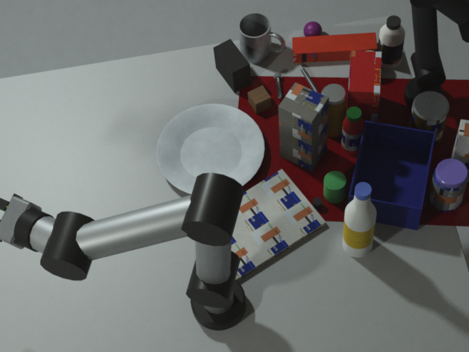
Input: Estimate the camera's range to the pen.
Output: 2.16 m
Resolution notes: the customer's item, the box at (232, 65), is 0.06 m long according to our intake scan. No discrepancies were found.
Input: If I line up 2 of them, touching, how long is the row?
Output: 0.12 m
